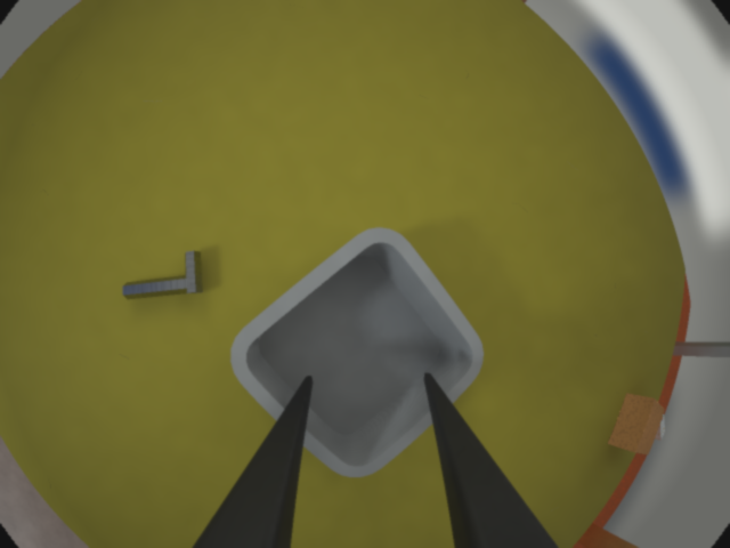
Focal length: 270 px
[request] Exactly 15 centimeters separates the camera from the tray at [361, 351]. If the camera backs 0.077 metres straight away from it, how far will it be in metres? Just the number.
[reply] 0.227
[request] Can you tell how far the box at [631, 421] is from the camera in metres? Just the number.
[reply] 0.194
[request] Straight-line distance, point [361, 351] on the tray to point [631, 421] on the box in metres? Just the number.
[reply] 0.376
